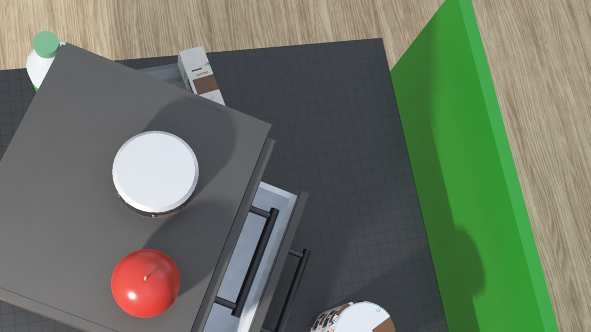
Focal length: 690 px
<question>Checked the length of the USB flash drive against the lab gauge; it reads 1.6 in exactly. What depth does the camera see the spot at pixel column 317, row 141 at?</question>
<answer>About 42 in.</answer>
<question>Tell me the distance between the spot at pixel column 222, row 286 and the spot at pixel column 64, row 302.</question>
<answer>About 12.9 in.</answer>
